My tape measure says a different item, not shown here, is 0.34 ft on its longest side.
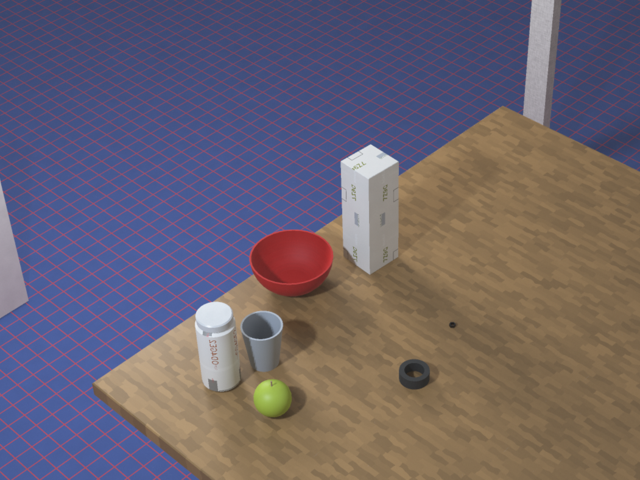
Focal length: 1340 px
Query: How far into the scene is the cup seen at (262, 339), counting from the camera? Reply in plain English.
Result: 6.9 ft, roughly.
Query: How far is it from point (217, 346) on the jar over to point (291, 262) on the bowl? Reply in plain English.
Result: Straight line: 1.1 ft.
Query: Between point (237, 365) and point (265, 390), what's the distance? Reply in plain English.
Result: Roughly 0.3 ft in a straight line.
